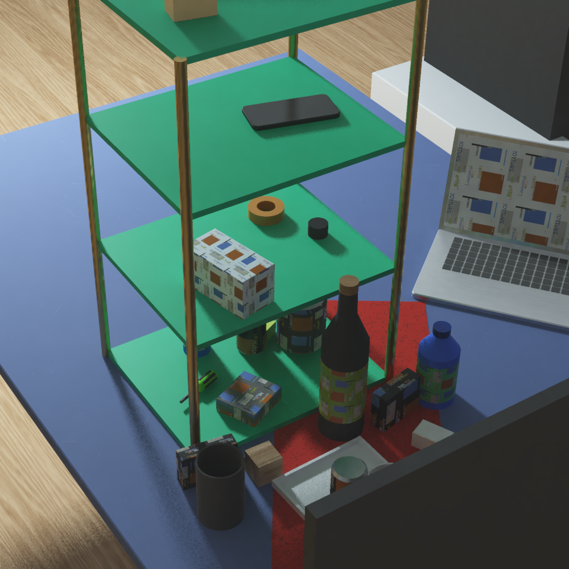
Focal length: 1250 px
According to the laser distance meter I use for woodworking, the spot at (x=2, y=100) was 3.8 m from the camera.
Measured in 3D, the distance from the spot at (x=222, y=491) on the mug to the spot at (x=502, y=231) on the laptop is 0.79 m.
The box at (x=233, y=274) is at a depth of 1.61 m.
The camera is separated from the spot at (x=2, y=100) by 3.8 m.
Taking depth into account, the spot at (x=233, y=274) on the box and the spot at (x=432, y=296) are 0.5 m apart.
